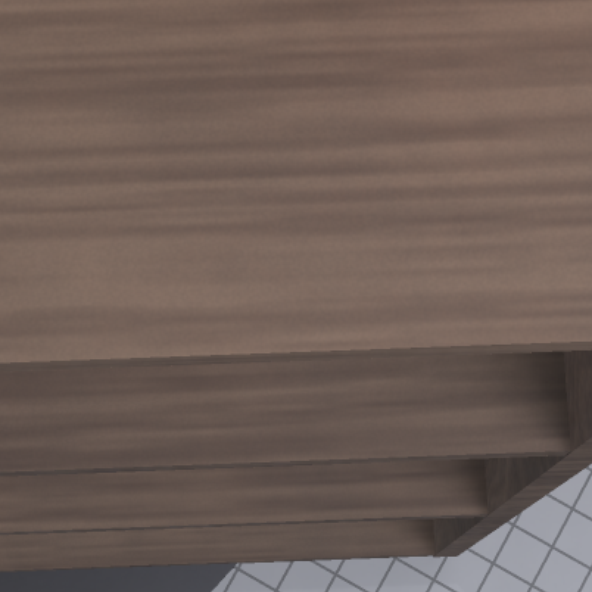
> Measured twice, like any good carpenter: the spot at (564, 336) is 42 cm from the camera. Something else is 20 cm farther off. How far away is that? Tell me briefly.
That comes to 62 cm.
